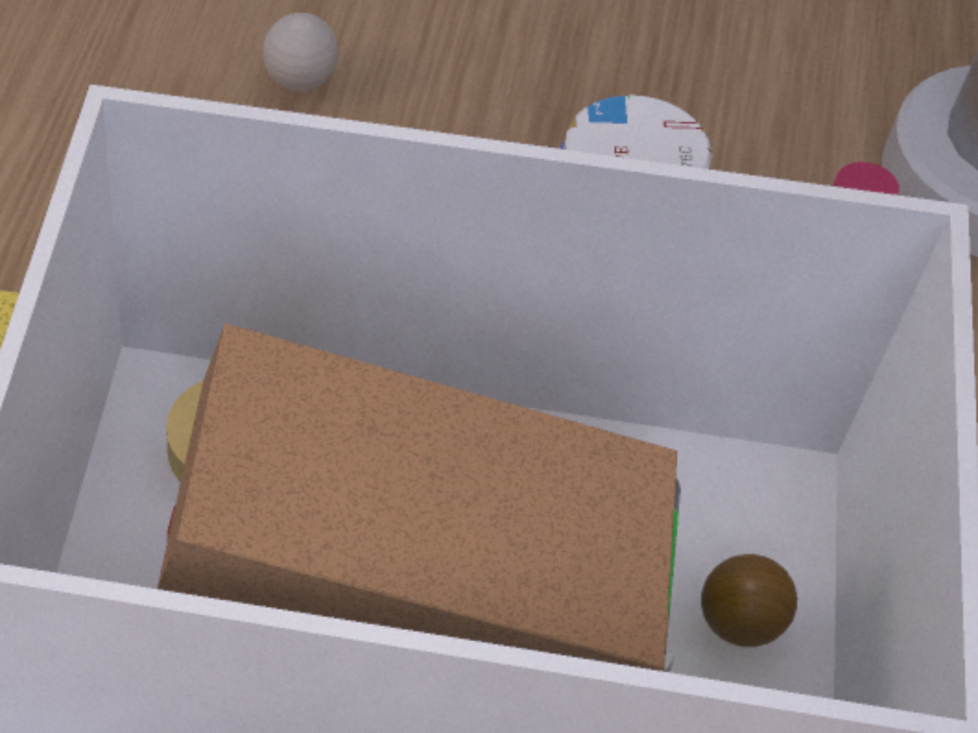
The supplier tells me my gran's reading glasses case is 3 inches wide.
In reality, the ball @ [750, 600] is 1.6 inches wide.
